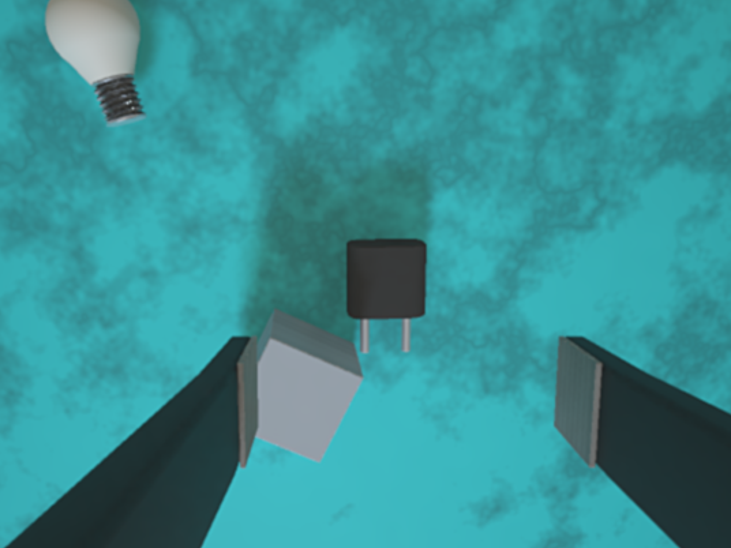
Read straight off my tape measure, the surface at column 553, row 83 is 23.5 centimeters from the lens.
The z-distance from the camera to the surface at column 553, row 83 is 23.5 centimeters.
